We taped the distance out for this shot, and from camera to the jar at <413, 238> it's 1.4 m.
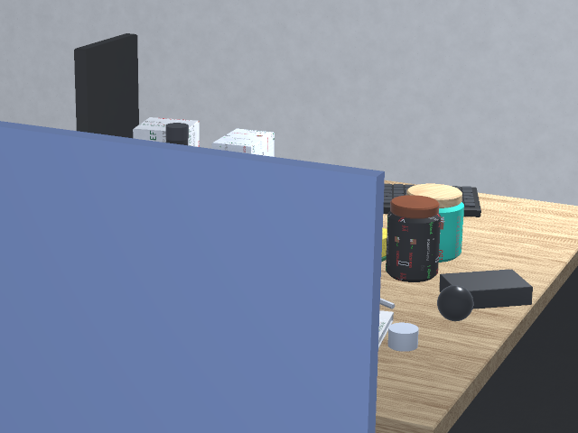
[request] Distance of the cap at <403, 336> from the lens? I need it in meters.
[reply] The cap at <403, 336> sits 1.24 m from the camera.
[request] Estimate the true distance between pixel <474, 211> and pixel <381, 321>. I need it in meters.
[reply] Taking depth into account, pixel <474, 211> and pixel <381, 321> are 0.38 m apart.
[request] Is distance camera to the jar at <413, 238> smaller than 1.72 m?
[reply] yes
